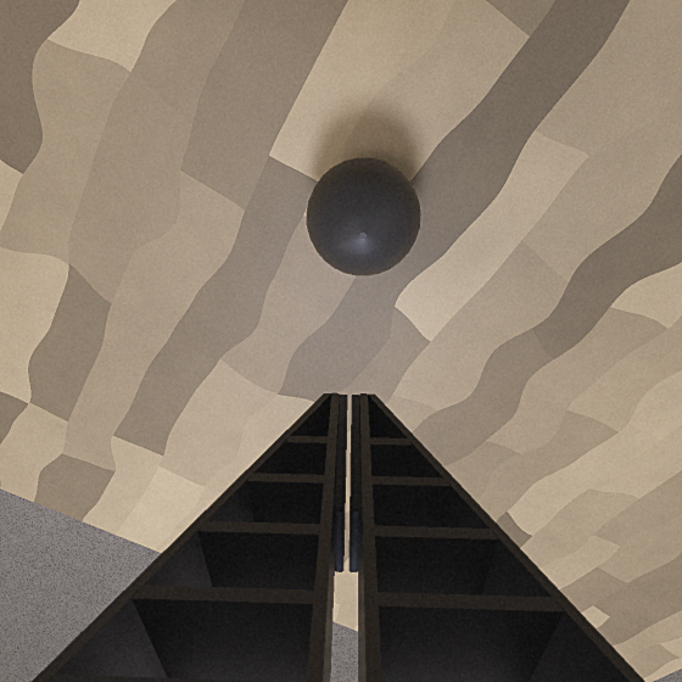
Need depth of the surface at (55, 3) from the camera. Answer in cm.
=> about 18.1cm
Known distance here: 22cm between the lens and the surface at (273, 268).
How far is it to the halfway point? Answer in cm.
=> 11cm
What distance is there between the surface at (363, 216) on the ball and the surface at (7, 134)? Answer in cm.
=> about 16.2cm
